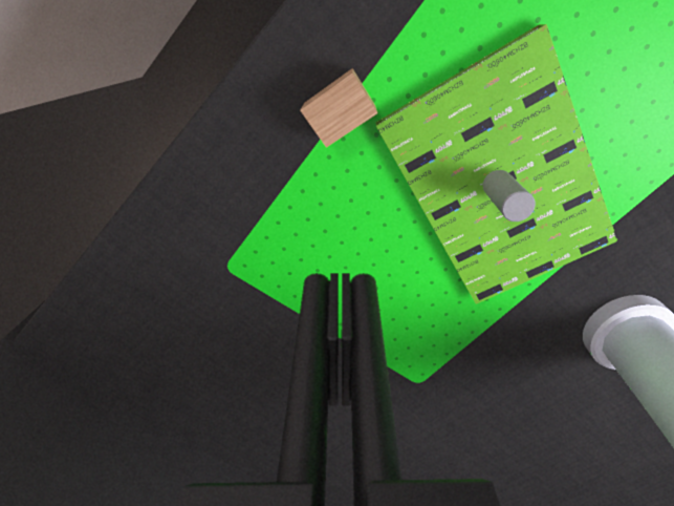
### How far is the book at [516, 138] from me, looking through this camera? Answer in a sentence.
The camera is separated from the book at [516, 138] by 33 centimeters.

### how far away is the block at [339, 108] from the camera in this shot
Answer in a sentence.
The distance from the camera to the block at [339, 108] is 30.5 centimeters.

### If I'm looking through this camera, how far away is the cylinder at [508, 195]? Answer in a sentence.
The cylinder at [508, 195] is at a depth of 30.1 centimeters.

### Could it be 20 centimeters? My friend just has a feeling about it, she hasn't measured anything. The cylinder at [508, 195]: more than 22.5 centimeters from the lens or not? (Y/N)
Y.

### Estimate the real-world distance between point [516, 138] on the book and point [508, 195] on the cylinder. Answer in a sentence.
Taking depth into account, point [516, 138] on the book and point [508, 195] on the cylinder are 6.3 centimeters apart.

